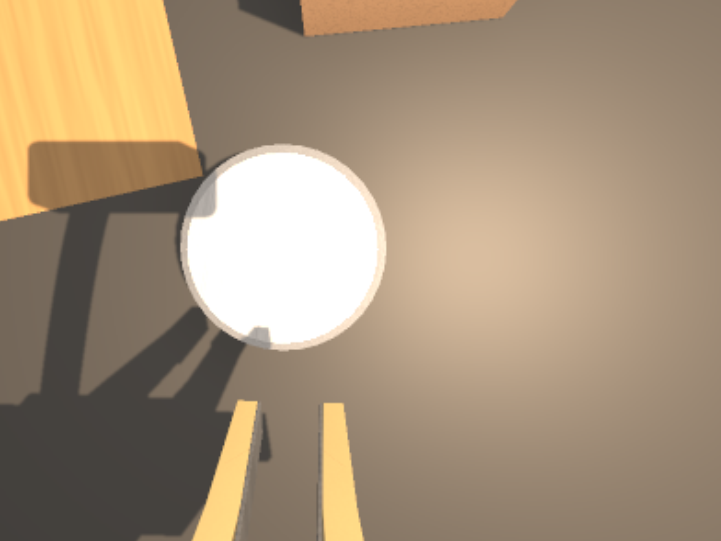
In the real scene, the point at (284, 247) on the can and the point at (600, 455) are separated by 18 centimeters, point to point.
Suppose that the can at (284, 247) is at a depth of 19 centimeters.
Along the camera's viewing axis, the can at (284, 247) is 19 centimeters out.
